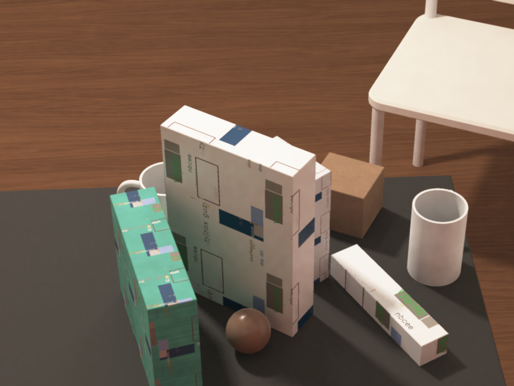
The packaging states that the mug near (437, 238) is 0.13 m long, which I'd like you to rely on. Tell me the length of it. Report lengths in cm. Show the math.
Real size ≈ 13.0 cm (given)
There's nothing to calculate: the length is 13.0 cm.
